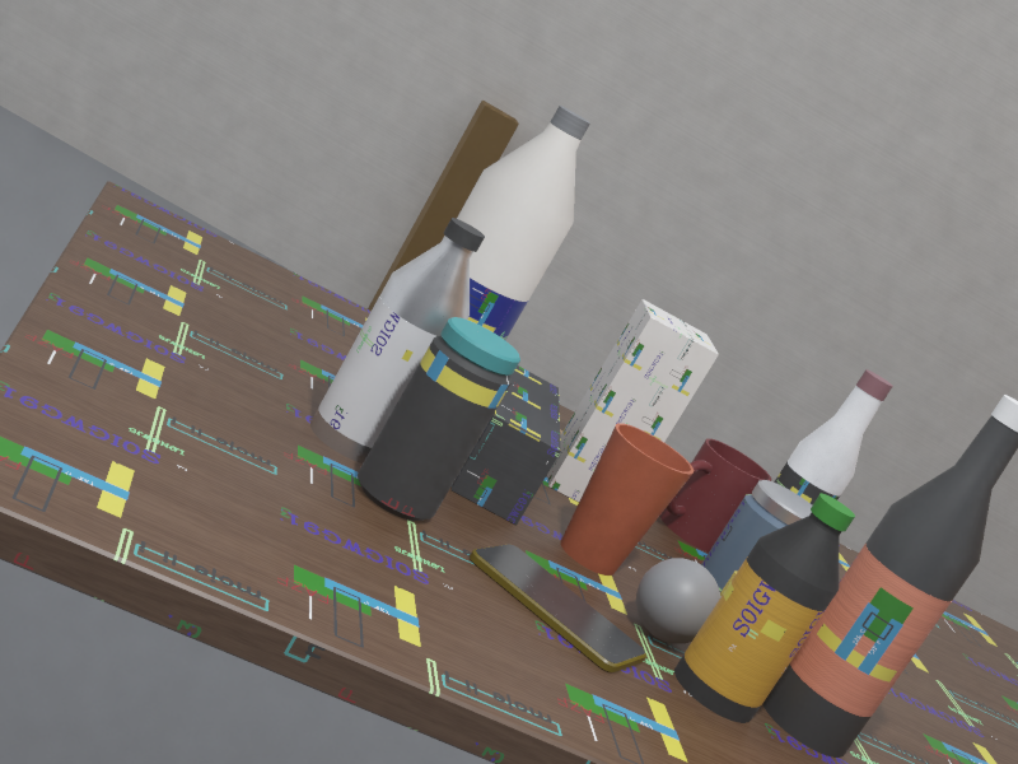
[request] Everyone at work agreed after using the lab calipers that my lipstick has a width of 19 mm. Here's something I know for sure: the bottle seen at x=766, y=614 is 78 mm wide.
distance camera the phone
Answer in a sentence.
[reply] The depth of the phone is 1258 mm.
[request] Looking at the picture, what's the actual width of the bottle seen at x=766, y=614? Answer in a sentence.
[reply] The bottle seen at x=766, y=614 has a width of 78 mm.
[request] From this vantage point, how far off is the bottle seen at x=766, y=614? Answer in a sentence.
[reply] The depth at the bottle seen at x=766, y=614 is 1233 mm.
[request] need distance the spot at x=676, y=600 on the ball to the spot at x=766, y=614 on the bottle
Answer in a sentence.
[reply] The Euclidean distance from the spot at x=676, y=600 on the ball to the spot at x=766, y=614 on the bottle measures 98 mm.
